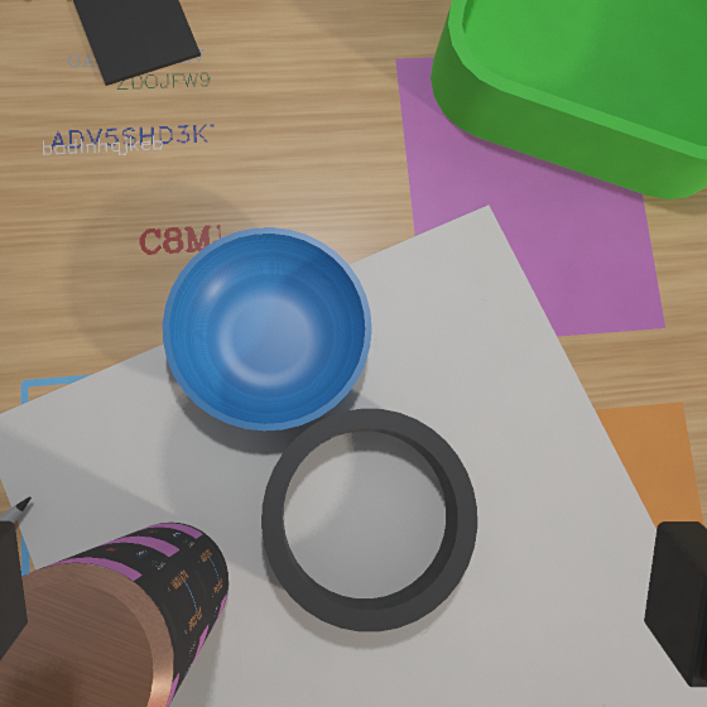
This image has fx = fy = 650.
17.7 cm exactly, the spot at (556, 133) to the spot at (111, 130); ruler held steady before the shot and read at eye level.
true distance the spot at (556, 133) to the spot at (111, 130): 17.7 cm
